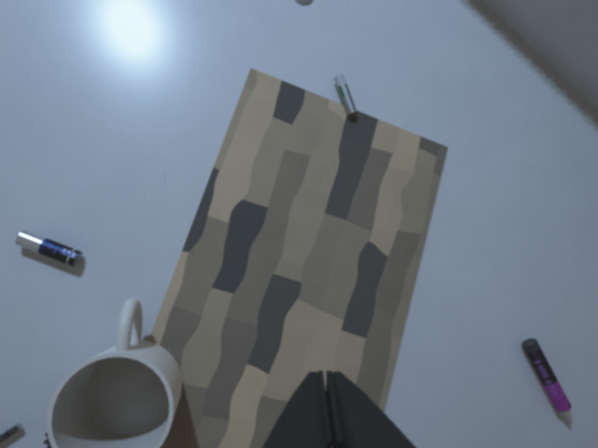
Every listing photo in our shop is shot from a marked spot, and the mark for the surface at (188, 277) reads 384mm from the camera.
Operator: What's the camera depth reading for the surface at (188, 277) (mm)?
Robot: 384mm
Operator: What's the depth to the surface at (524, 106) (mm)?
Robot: 497mm
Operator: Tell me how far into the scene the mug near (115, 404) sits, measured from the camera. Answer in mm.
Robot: 351mm
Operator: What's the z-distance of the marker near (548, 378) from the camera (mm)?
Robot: 428mm
